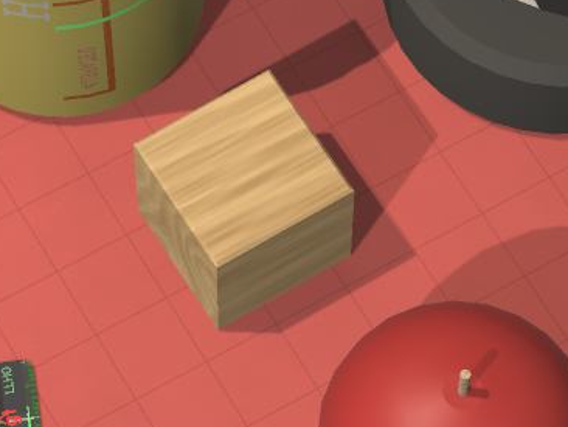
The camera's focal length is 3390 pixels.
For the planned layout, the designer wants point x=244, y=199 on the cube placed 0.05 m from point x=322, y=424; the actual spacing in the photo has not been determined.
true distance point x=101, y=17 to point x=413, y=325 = 0.11 m
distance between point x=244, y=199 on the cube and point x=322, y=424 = 0.06 m
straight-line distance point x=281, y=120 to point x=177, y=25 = 0.05 m
